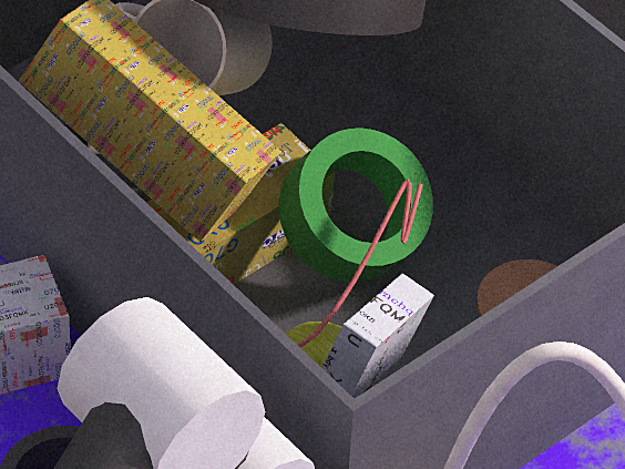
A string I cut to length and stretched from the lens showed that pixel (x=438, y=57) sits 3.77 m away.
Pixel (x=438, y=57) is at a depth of 3.77 m.
